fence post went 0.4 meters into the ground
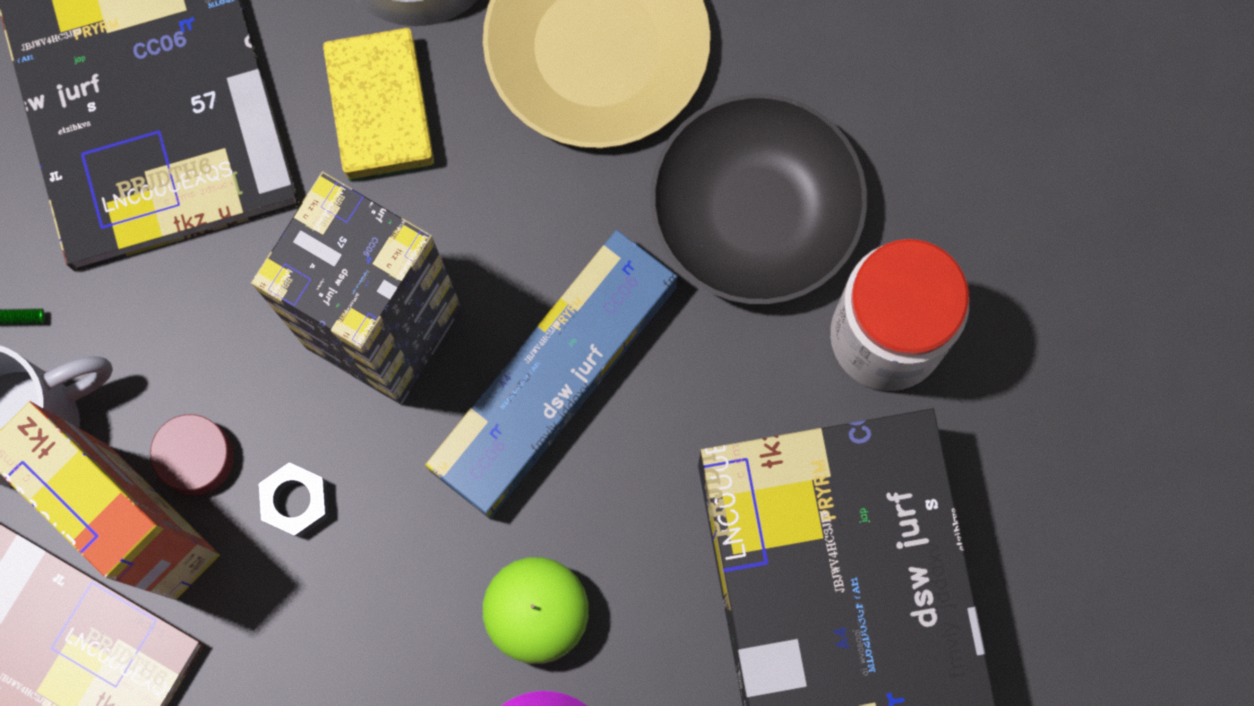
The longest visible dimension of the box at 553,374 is 0.19 meters.
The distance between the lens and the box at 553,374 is 1.35 meters.
